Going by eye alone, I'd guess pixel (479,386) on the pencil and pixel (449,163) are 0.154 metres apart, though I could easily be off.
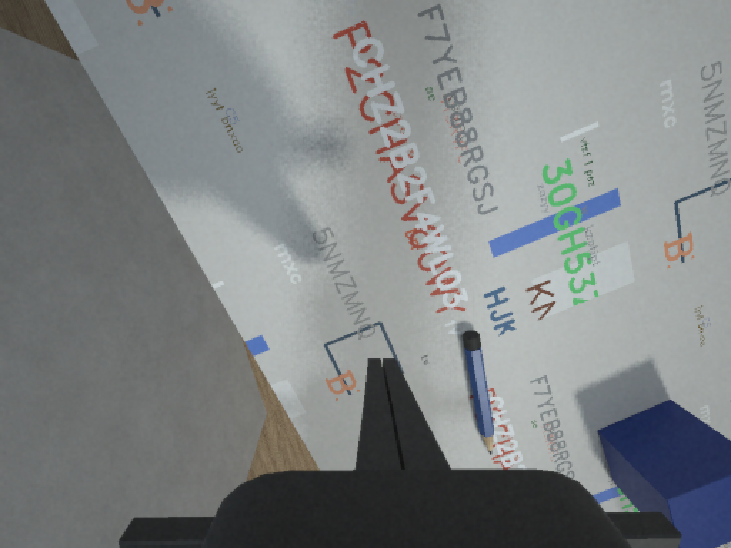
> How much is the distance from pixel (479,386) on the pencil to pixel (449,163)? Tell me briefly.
Approximately 0.132 metres.
